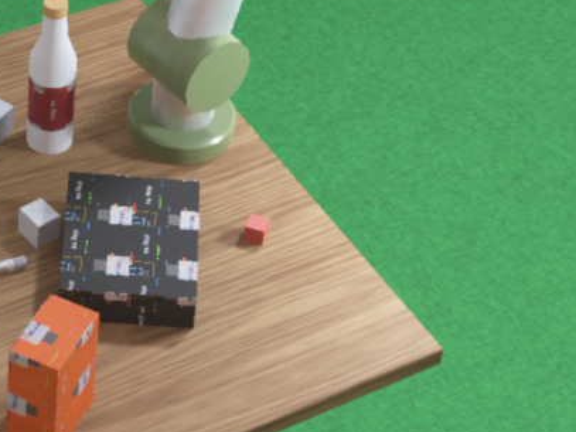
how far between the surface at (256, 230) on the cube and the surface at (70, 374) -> Approximately 0.42 metres.
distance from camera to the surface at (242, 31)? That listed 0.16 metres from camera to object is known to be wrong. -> Approximately 4.23 metres.
